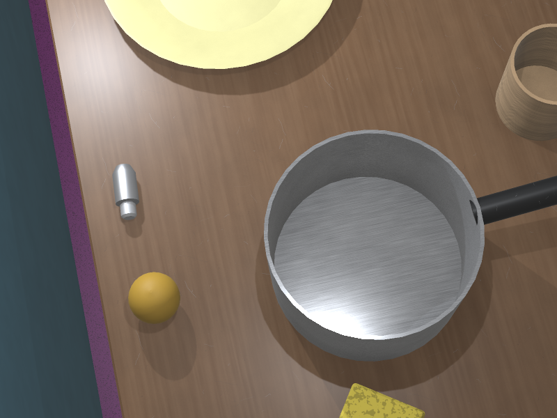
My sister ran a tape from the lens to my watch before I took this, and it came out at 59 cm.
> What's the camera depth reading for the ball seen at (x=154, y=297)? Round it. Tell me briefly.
90 cm from the camera.
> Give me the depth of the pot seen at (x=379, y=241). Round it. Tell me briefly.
The depth is 95 cm.
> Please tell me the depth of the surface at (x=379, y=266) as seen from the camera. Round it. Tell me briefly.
Approximately 94 cm.
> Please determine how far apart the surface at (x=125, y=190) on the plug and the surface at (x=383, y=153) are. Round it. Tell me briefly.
It comes to 22 cm.
